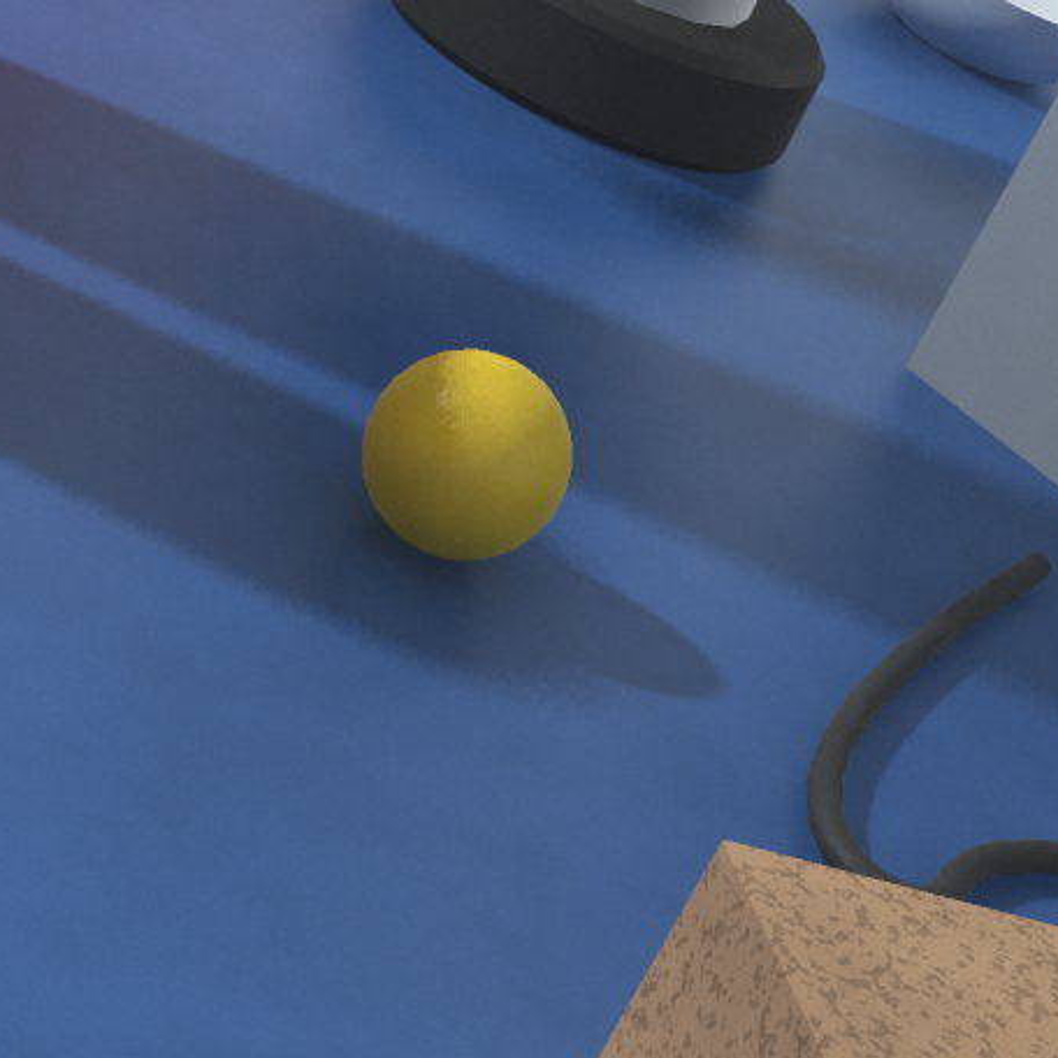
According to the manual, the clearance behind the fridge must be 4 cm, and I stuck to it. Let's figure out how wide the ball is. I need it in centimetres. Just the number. 4
